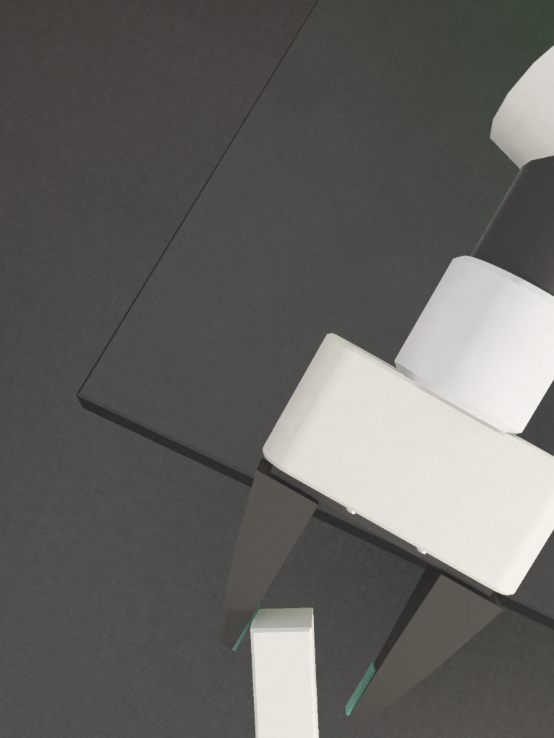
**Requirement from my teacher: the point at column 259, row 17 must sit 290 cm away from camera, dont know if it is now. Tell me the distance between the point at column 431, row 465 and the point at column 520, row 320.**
Close to 6.9 cm.

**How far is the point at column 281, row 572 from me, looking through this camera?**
127.9 cm or so.

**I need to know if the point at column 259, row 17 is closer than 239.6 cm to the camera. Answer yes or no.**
yes

